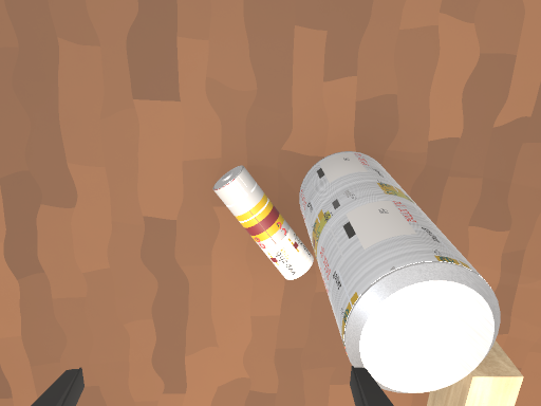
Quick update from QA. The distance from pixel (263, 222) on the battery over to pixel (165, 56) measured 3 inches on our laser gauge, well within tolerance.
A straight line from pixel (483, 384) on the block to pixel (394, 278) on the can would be 5.5 inches long.
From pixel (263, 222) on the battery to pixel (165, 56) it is 3 inches.
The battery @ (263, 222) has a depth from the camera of 7.9 inches.
